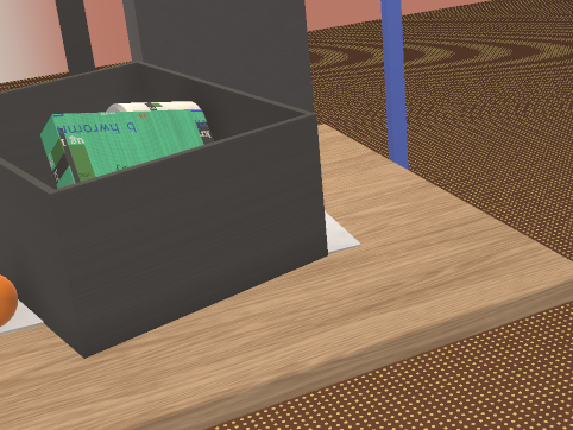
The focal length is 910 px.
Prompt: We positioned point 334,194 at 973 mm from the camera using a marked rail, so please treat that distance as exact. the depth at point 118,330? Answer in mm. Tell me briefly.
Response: The depth is 722 millimetres.

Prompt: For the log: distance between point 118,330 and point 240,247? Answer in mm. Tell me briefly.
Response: I get 123 millimetres.

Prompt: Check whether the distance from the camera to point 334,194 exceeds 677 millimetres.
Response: yes

